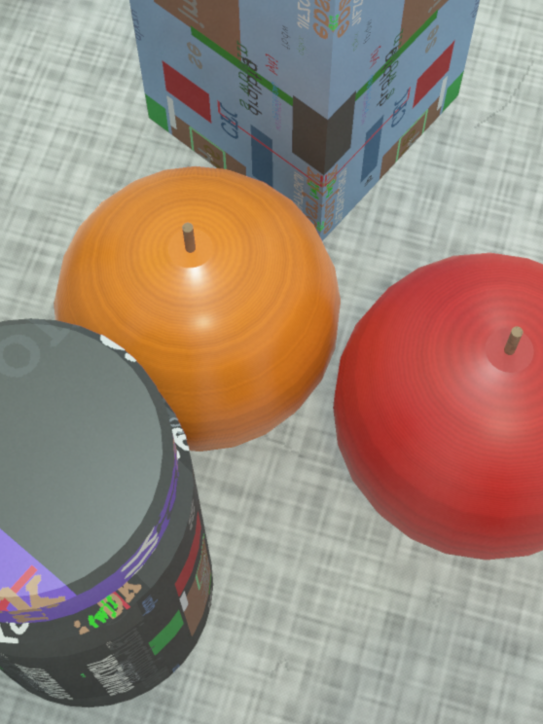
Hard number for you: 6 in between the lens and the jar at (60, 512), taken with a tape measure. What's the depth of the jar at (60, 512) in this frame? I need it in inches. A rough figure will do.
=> 6 in
